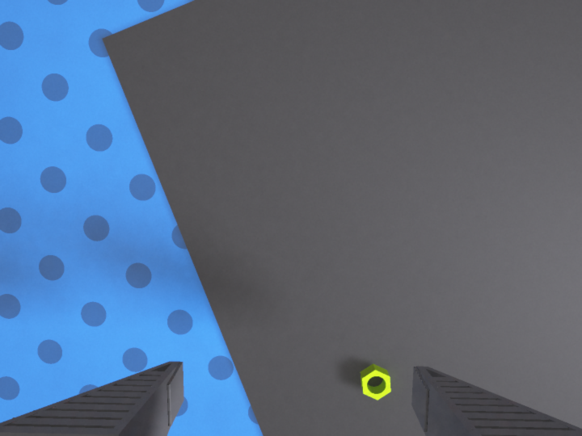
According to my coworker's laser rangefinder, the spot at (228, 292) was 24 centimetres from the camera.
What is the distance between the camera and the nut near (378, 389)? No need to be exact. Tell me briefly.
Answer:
24 centimetres.
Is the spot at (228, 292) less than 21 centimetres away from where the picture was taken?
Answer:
no
